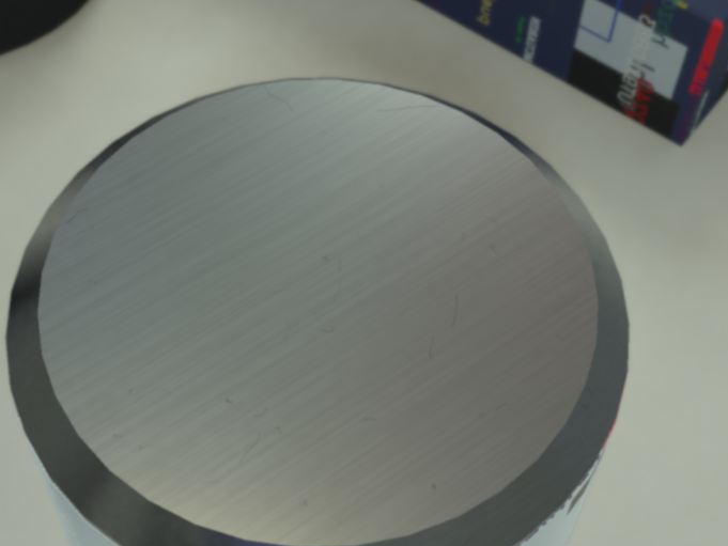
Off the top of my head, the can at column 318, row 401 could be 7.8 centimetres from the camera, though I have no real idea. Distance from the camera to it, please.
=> around 13.2 centimetres
